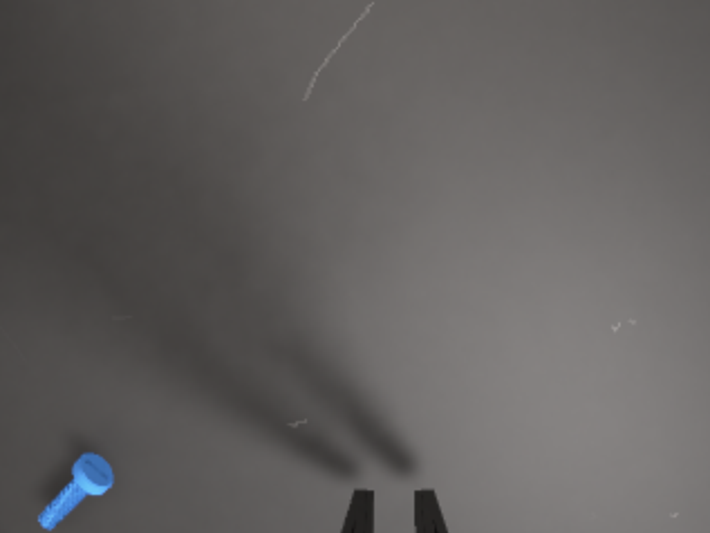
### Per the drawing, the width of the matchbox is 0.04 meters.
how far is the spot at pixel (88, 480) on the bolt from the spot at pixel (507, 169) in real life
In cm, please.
12.9

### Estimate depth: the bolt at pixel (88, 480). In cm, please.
13

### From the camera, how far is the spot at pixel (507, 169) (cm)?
11.7

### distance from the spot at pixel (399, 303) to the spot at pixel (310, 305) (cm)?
2

